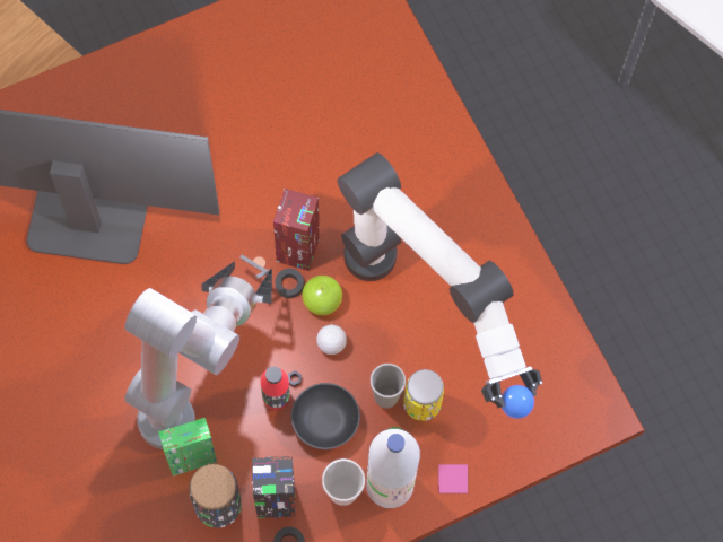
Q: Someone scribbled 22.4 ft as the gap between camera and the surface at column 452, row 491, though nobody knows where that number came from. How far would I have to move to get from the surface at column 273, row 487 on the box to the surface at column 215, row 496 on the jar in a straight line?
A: Looks like 0.4 ft.
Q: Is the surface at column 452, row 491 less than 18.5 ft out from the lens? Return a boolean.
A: True
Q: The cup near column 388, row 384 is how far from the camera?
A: It's 10.4 ft away.
